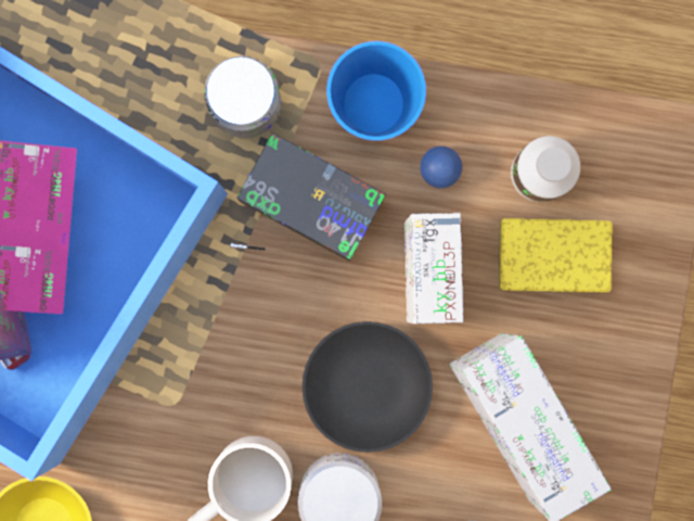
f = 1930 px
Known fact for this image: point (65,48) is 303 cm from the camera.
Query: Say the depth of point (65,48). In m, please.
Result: 3.03
